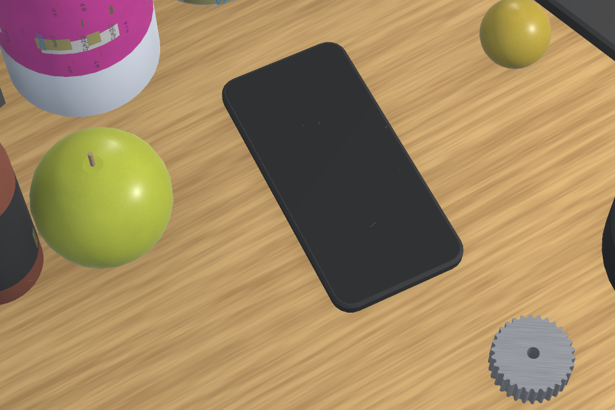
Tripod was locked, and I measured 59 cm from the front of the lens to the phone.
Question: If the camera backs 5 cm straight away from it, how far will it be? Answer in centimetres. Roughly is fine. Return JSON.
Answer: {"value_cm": 64}

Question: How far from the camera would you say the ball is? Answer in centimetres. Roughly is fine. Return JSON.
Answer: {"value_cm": 60}

